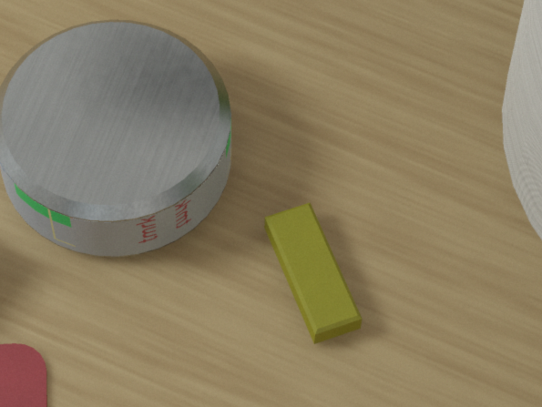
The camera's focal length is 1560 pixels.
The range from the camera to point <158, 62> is 56.2 cm.
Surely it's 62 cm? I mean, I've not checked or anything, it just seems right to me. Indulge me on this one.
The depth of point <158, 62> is 56.2 cm.
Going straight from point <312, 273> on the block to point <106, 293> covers 7.4 cm.
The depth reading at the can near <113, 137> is 54.6 cm.
